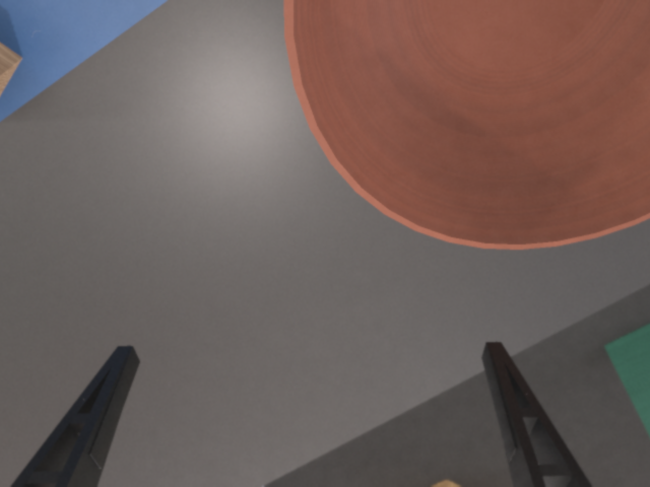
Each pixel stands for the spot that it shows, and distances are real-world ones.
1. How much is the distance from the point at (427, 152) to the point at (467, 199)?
My estimate is 2.9cm.
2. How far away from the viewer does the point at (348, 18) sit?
Looks like 19.6cm.
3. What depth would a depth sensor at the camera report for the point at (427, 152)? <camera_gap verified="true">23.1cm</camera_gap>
I'll go with the given 23.1cm.
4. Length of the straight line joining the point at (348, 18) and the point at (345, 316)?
I get 21.8cm.
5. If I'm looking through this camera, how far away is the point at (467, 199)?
That's 22.9cm.
